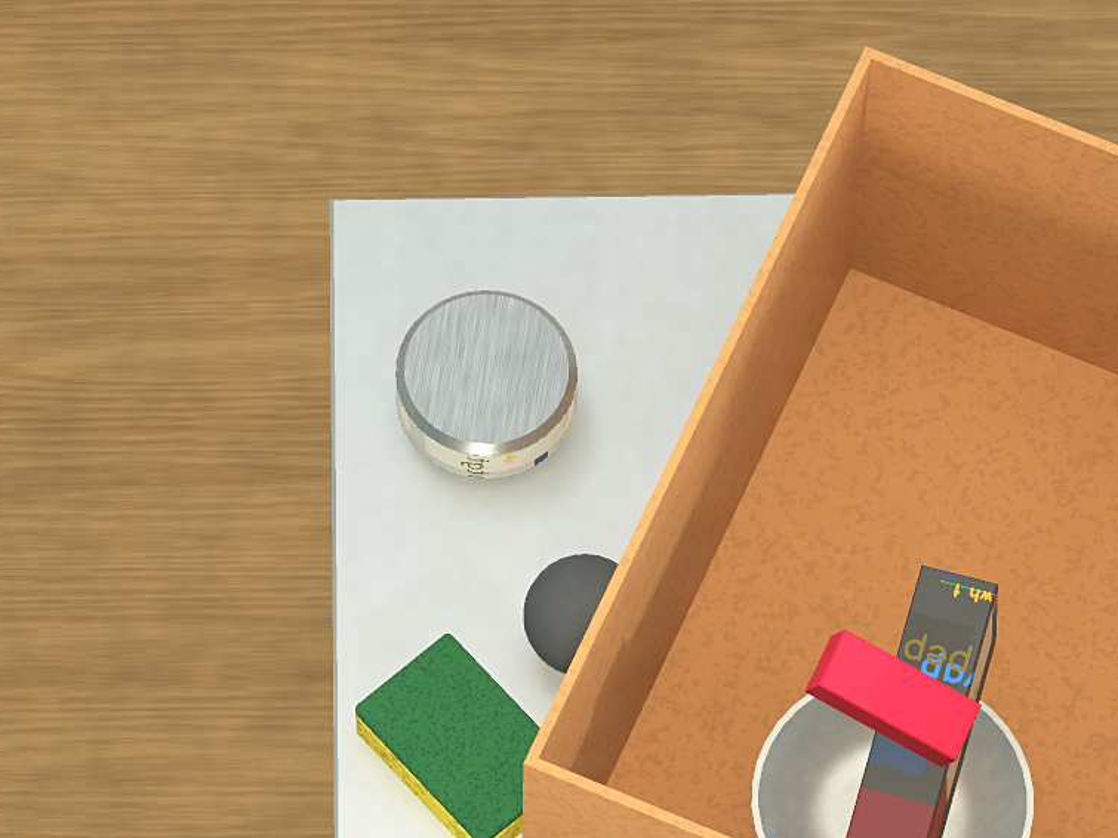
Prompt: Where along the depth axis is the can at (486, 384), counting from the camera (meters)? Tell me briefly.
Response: Maybe 3.72 meters.

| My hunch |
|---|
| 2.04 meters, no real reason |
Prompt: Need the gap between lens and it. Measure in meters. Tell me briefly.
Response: 3.72 meters.

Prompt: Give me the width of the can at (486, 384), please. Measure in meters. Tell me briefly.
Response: Roughly 0.08 meters.

